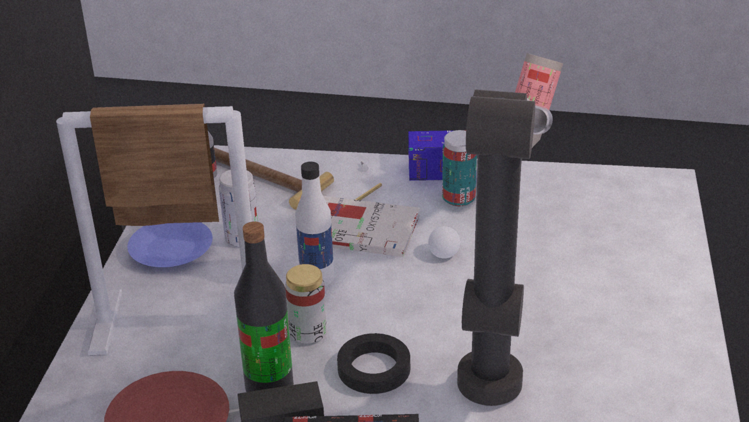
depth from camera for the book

6.9 feet

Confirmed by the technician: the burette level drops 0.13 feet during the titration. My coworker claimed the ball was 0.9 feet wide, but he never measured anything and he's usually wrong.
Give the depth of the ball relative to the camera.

6.6 feet

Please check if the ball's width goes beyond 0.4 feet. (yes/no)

no

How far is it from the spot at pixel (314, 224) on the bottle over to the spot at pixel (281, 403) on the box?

1.1 feet

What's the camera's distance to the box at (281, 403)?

5.5 feet

